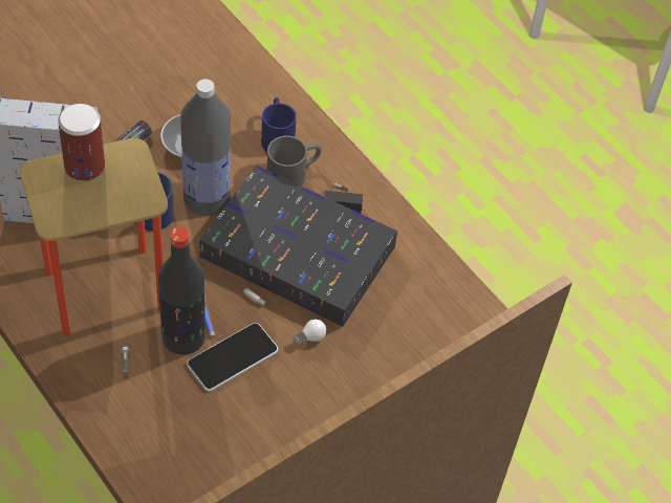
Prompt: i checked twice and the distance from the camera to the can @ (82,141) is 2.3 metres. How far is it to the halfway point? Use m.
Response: 1.15 metres.

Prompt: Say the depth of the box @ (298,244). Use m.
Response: Around 2.65 metres.

